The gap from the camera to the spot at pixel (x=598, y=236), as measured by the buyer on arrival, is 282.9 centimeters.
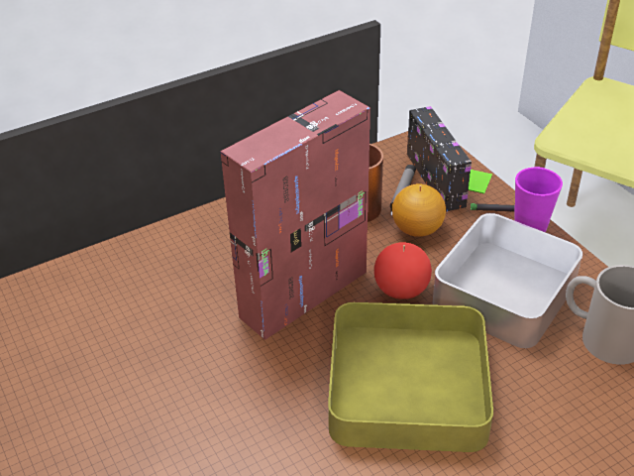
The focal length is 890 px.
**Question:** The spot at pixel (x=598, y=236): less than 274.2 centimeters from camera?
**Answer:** no

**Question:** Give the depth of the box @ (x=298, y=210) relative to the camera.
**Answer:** It's 118.6 centimeters away.

